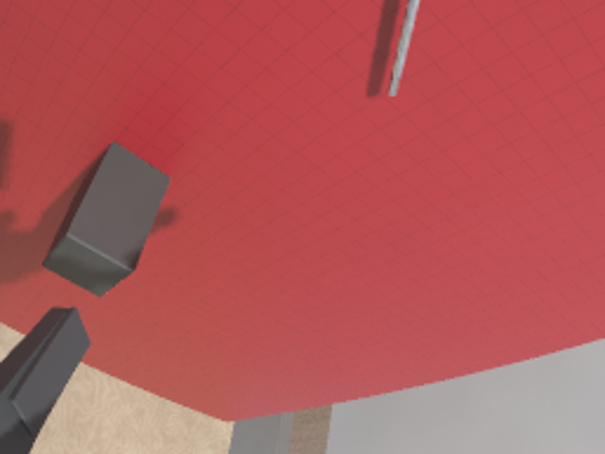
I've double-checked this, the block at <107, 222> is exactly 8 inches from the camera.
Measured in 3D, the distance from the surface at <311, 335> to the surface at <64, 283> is 7 inches.
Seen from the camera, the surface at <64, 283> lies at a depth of 14 inches.
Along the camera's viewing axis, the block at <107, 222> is 8 inches out.
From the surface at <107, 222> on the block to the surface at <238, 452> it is 36 inches.
